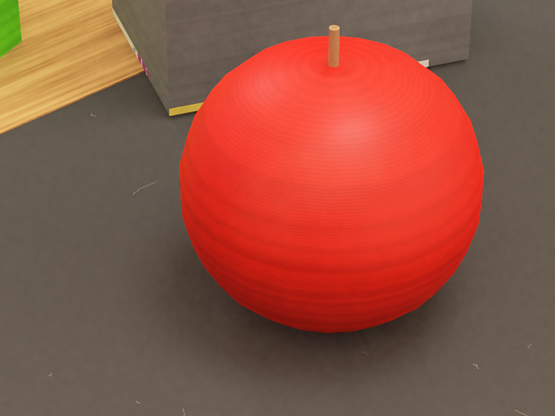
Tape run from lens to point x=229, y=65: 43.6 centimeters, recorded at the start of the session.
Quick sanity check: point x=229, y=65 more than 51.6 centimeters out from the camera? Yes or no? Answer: no
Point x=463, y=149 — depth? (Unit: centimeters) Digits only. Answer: 35.8
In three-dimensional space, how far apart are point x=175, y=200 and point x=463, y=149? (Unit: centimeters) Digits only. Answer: 7.9
